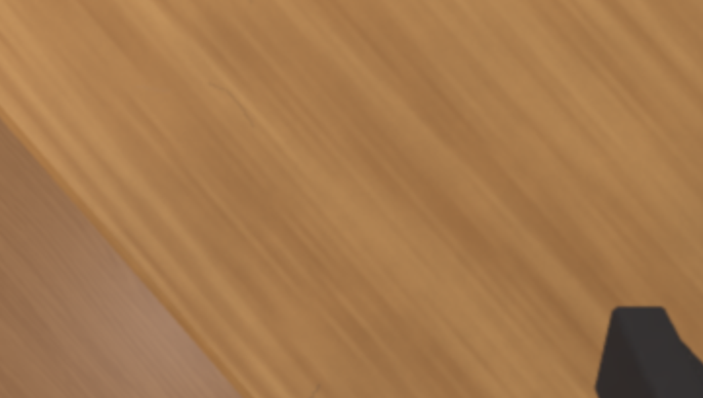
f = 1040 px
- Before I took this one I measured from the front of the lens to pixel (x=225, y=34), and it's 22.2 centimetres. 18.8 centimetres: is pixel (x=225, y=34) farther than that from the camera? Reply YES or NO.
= YES.
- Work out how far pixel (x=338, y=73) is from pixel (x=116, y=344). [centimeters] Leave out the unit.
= 120.2
